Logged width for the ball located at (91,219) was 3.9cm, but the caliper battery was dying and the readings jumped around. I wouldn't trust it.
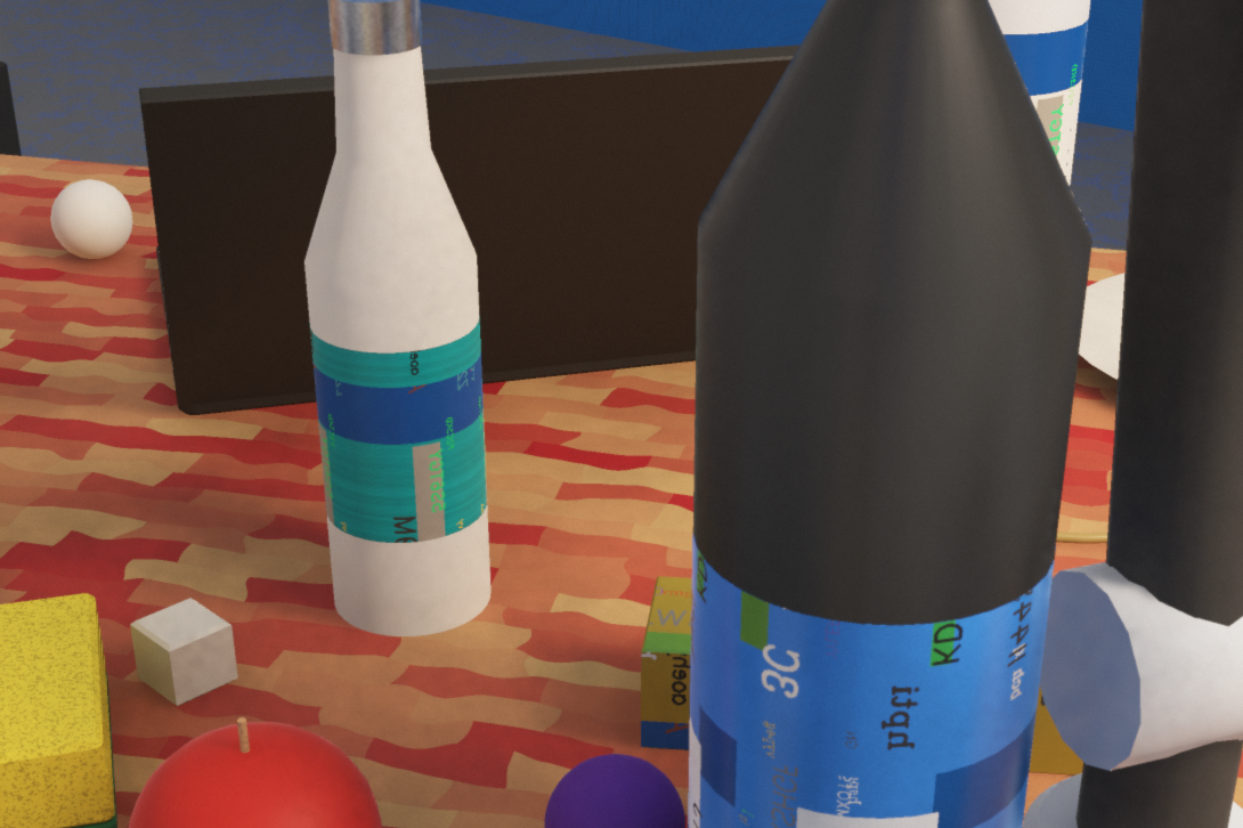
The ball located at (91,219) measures 4.2cm across.
